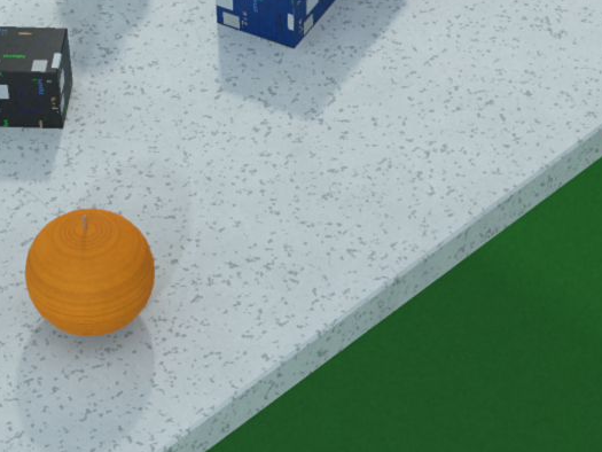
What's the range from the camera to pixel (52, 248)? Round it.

Roughly 1.5 m

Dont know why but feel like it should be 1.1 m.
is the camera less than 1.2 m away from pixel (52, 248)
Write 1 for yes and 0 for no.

0

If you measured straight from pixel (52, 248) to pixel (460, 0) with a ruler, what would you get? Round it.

Roughly 0.4 m

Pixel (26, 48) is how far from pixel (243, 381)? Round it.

Roughly 0.3 m

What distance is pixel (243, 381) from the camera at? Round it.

Roughly 1.5 m

